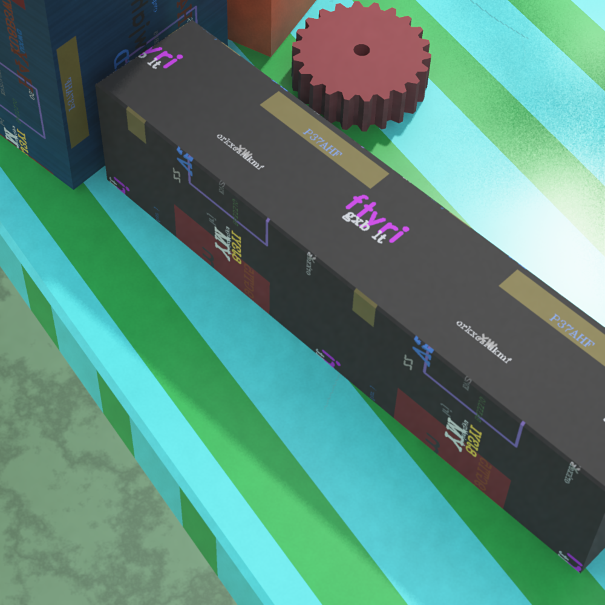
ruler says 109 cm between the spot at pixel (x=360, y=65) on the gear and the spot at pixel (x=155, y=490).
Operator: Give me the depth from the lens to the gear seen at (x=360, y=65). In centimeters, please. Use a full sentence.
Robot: The range from the camera to the gear seen at (x=360, y=65) is 57 cm.
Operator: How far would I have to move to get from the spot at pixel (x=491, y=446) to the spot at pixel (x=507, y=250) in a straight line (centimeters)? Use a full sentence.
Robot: Between the spot at pixel (x=491, y=446) and the spot at pixel (x=507, y=250), the distance is 10 cm.
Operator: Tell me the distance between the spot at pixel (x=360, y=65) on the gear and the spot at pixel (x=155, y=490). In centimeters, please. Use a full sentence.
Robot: In the real scene, the spot at pixel (x=360, y=65) on the gear and the spot at pixel (x=155, y=490) are separated by 109 cm, point to point.
